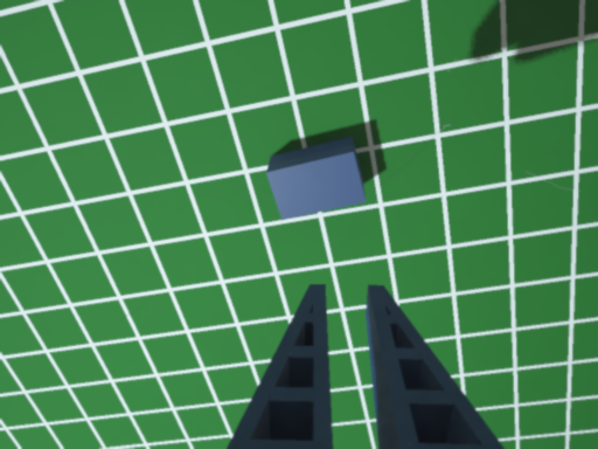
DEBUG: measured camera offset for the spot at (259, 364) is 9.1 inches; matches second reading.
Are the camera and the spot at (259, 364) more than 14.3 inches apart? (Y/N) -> N.
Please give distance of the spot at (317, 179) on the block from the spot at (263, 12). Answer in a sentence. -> The 3D distance between the spot at (317, 179) on the block and the spot at (263, 12) comes to 2.1 inches.
